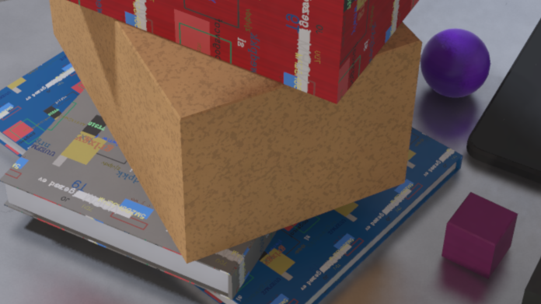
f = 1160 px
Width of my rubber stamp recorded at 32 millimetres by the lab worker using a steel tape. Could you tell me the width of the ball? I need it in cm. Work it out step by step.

Depth ≈ 65.6 cm
Edge pixels: (424, 78), (486, 47)
Size in the image = √((486 − 424)² + (78 − 47)²) = 69 px
True size = depth × size in the image / focal length = 65.6 × 69 / 1160 = 3.9 cm
